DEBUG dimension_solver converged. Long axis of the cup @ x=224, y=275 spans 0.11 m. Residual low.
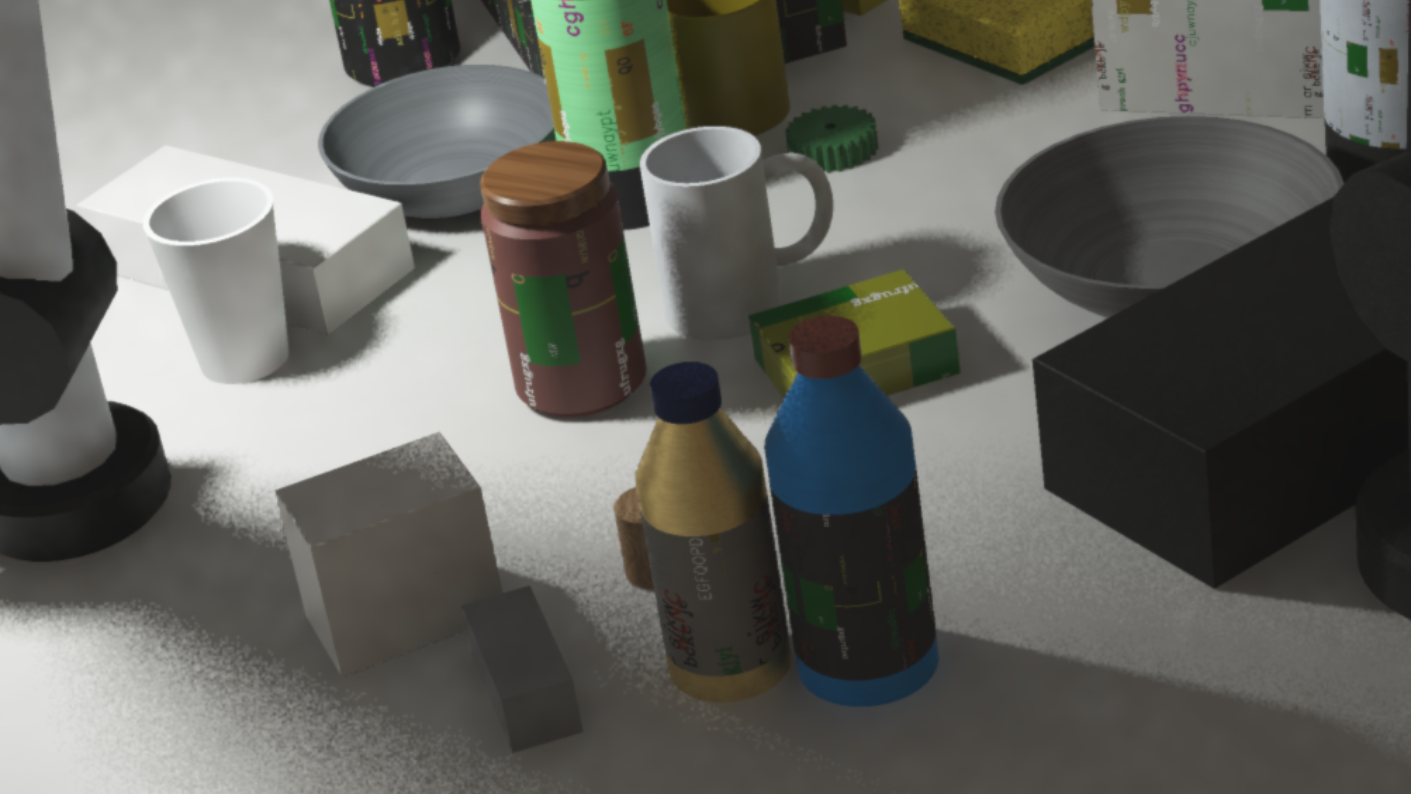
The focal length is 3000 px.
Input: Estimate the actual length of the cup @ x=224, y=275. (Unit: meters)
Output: 0.11
